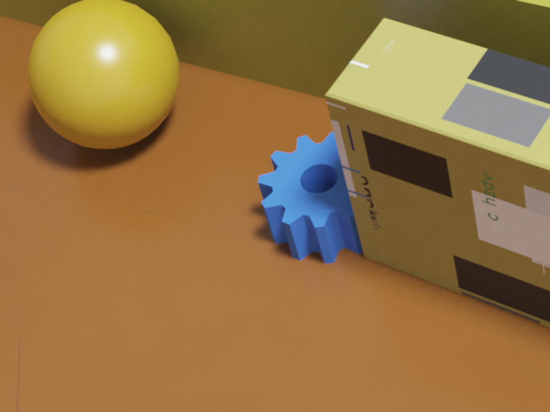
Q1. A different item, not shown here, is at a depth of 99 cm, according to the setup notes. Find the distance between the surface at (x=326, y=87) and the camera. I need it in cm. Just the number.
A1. 60

